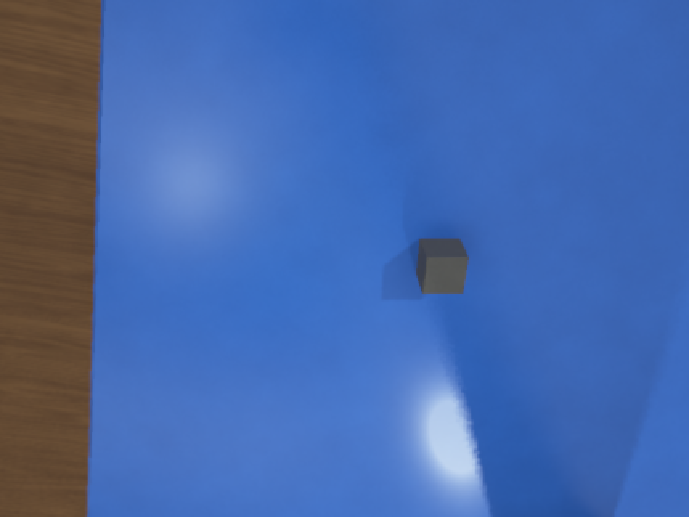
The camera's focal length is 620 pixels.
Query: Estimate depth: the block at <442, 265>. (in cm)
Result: 31.1 cm
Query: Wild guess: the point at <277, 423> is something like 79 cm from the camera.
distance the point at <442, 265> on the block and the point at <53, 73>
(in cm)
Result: 110.4 cm
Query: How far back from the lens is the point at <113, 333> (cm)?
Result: 34.4 cm
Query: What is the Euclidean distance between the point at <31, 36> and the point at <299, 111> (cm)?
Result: 106.5 cm
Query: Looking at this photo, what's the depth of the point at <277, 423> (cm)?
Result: 38.4 cm
